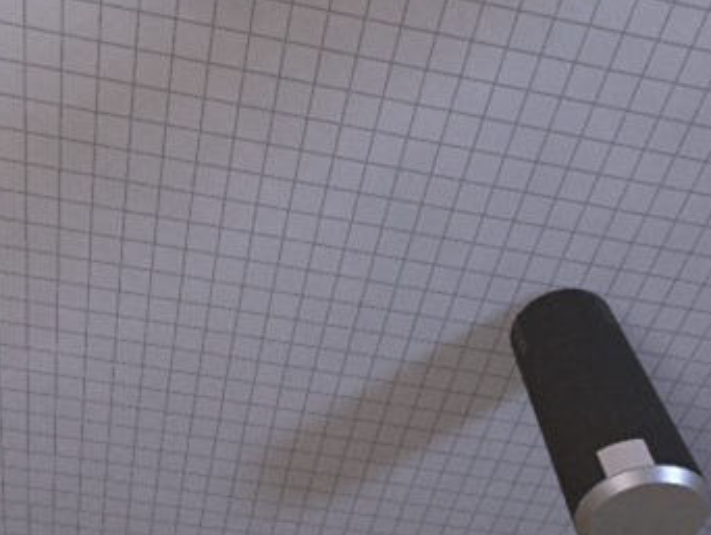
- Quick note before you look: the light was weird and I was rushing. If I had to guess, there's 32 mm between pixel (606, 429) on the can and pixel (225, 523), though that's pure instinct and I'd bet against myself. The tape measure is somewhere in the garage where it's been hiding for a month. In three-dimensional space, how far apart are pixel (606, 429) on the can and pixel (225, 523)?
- 267 mm
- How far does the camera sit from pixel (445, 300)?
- 415 mm
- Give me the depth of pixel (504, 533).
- 508 mm
